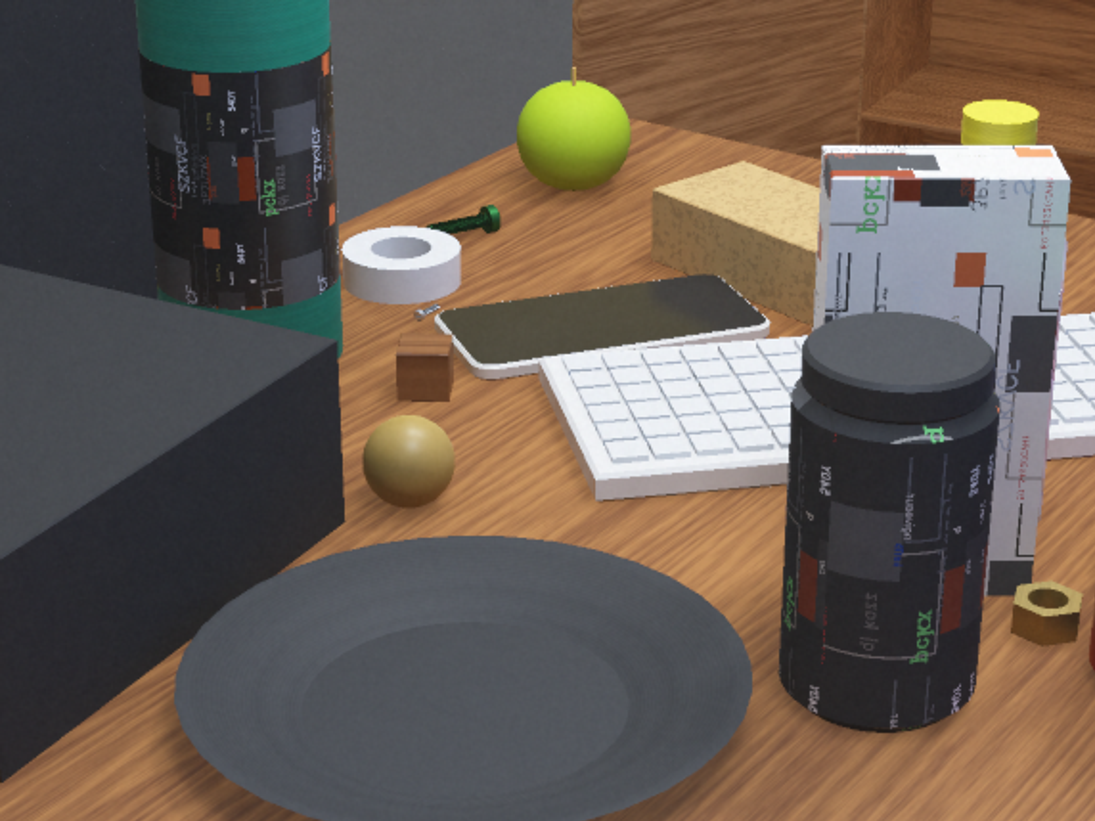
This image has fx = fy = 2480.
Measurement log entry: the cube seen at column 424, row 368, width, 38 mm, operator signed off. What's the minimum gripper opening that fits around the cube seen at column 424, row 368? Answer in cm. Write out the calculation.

Actual size = 3.8 cm (given)
Answer: 3.8 cm
